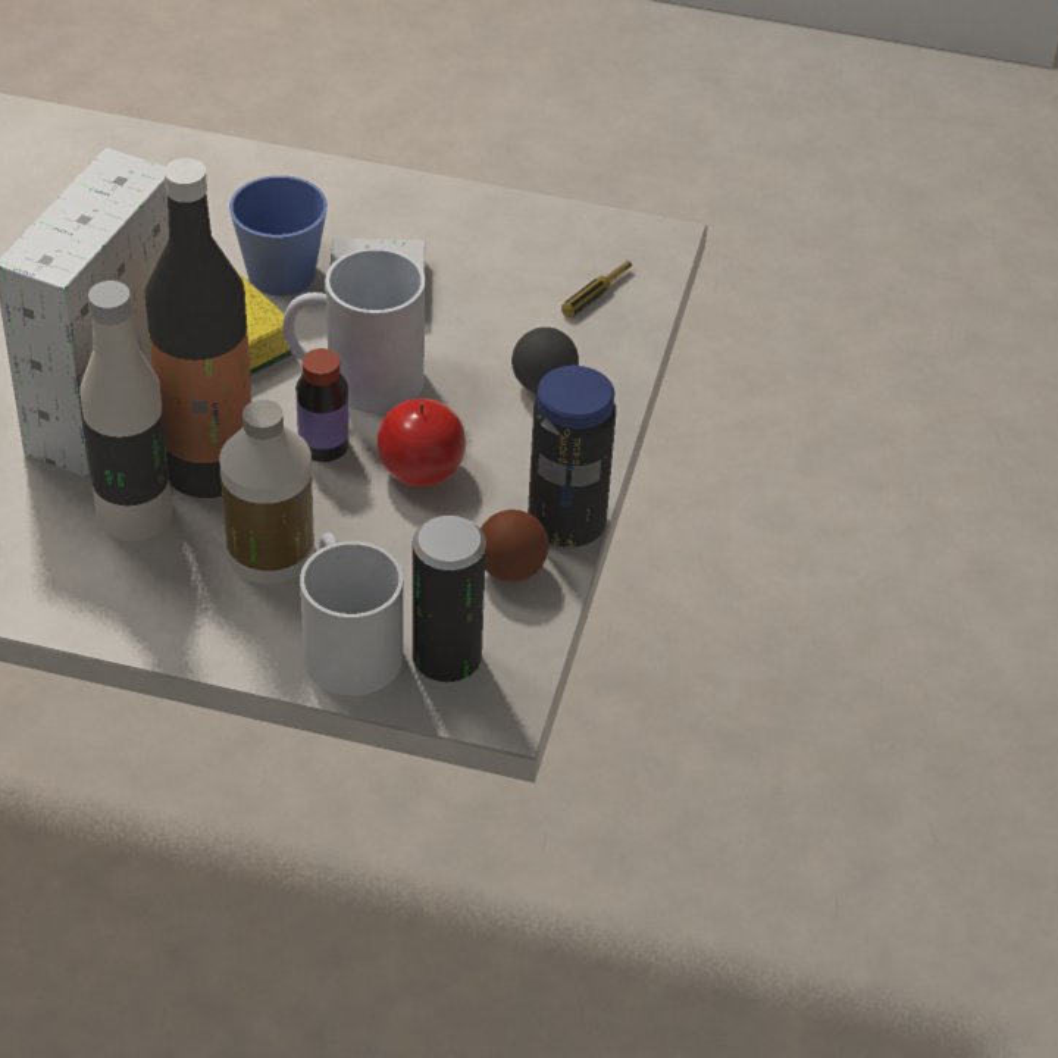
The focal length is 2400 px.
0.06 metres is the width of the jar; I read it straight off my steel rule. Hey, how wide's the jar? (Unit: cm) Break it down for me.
Actual size = 6.0 cm (given)
There's nothing to calculate: the width is 6.0 cm.
